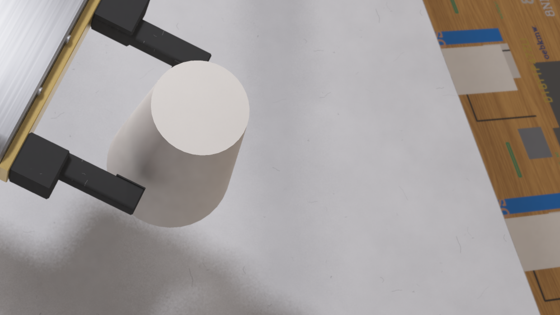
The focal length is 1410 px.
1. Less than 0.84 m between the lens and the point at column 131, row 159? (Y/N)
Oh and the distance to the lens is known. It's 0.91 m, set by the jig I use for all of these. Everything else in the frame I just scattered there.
N
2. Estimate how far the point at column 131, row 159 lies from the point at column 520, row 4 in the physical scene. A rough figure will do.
about 1.71 m
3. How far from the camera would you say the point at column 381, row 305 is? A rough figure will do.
about 1.21 m
